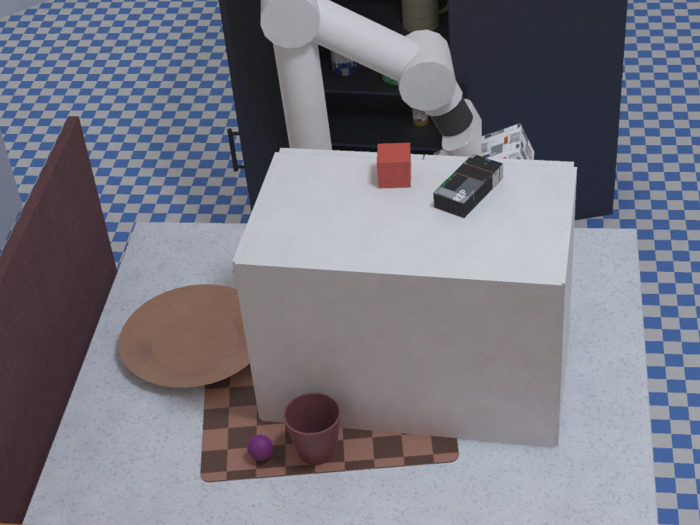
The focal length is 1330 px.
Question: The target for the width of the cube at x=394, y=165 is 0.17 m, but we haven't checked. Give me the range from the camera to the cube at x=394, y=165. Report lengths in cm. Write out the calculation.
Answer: True span: about 5.0 cm
Edge pixels: (377, 165), (410, 165)
Span in the image = 410 - 377 = 33 px
Distance = focal length * true span / span in the image = 1330 * 5.0 / 33 = 201.5 cm
